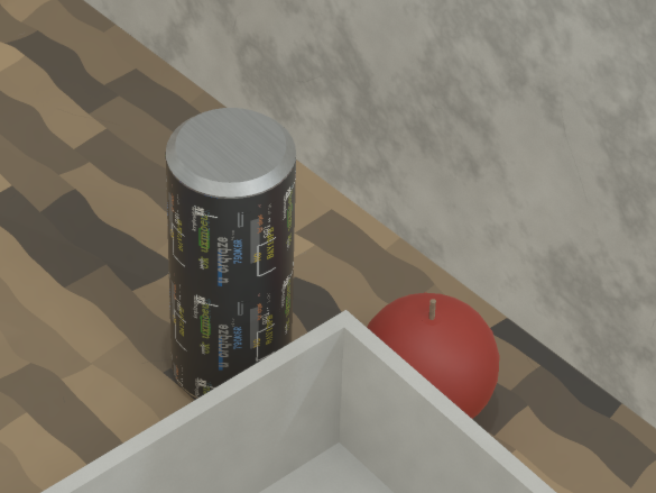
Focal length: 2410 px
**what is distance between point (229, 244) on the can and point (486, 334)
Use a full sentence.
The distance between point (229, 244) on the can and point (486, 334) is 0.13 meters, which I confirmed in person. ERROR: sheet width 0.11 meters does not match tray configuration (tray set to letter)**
From point (229, 244) on the can to point (486, 334) it is 0.13 meters.

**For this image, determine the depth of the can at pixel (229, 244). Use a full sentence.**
The camera is separated from the can at pixel (229, 244) by 1.04 meters.

